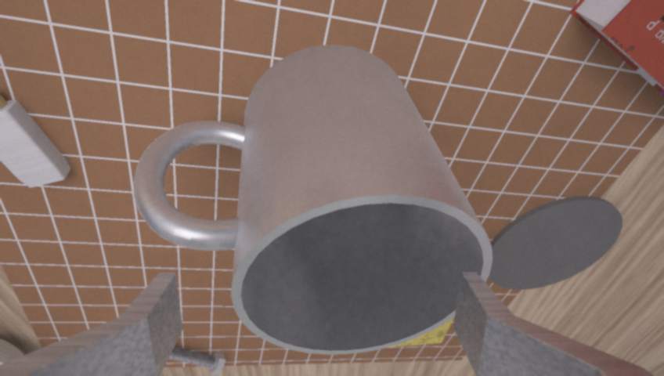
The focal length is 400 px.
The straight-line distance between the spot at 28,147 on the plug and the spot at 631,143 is 13 inches.
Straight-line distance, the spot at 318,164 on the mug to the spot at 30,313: 11 inches.
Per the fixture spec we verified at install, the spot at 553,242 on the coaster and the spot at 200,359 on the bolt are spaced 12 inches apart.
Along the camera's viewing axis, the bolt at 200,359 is 13 inches out.
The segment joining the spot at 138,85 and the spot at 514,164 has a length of 9 inches.
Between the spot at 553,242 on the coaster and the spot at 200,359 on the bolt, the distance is 12 inches.
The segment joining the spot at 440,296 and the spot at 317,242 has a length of 3 inches.
